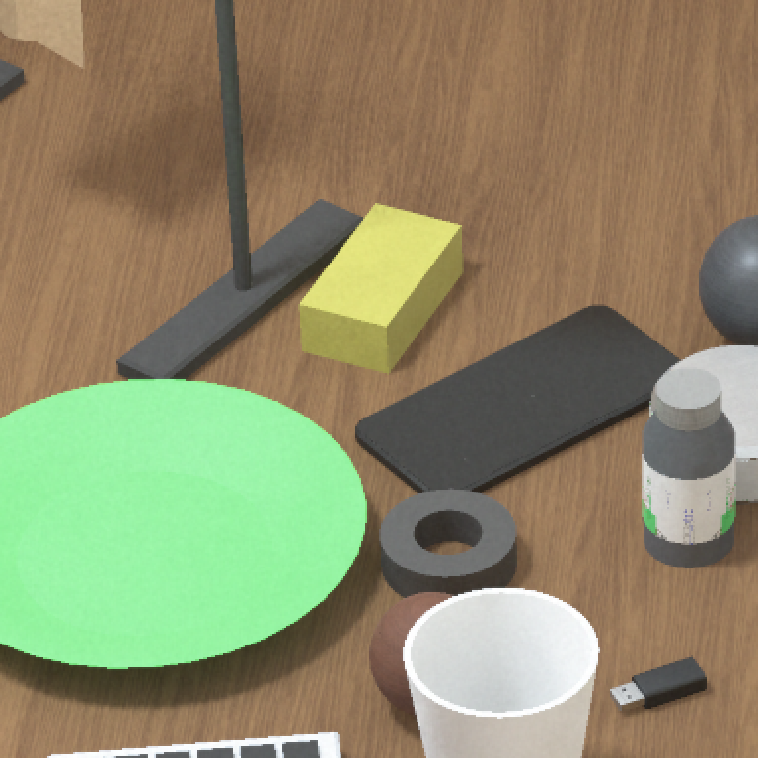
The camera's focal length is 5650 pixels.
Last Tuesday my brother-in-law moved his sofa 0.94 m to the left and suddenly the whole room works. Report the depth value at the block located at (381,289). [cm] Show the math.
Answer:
Real size ≈ 5.4 cm
Edge pixels: (337, 255), (426, 321)
Size in pixels = √((426 - 337)² + (321 - 255)²) = 111 px
Distance = focal length × real size / size in pixels = 5650 × 5.4 / 111 = 274.9 cm
